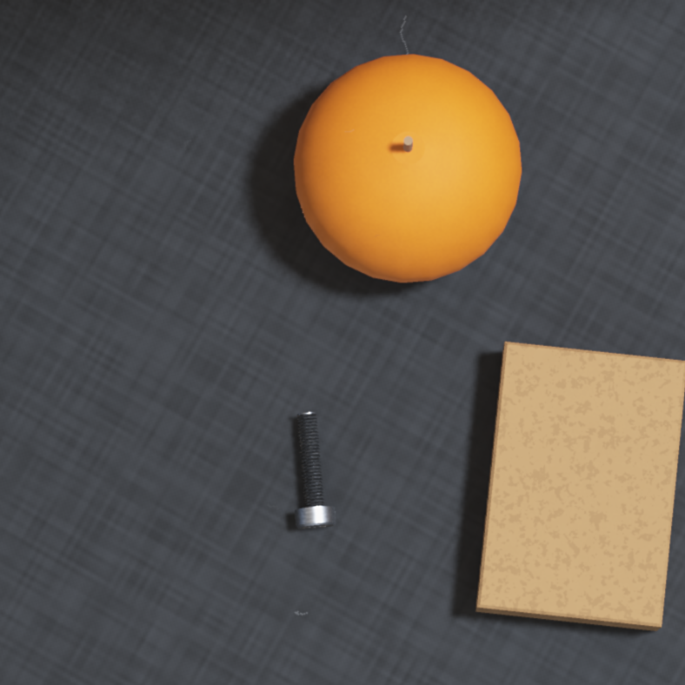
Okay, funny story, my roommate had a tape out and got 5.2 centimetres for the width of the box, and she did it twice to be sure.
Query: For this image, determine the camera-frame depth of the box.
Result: 100.8 centimetres
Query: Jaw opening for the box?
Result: 5.2 centimetres
